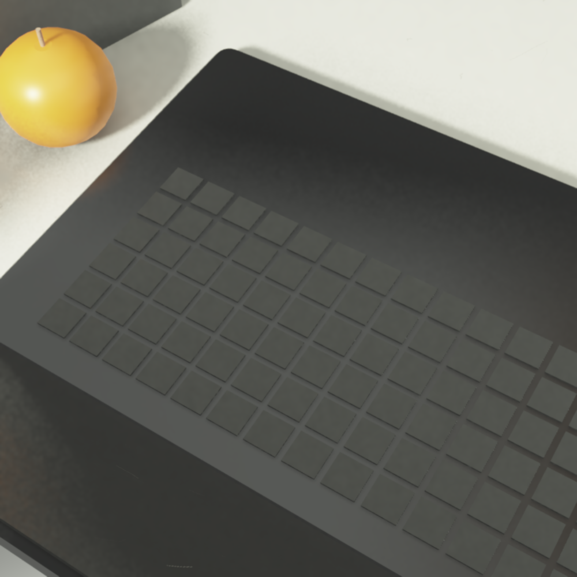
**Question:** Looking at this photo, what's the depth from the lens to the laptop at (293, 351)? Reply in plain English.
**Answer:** Along the camera's viewing axis, the laptop at (293, 351) is 43.3 cm out.

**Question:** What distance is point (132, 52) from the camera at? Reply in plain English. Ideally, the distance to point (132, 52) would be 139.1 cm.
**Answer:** Point (132, 52) has a depth from the camera of 57 cm.

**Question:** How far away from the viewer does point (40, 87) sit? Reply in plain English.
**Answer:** The range from the camera to point (40, 87) is 48.2 cm.

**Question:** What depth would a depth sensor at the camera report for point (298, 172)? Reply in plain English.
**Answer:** Measured from the camera, point (298, 172) is 49.5 cm away.

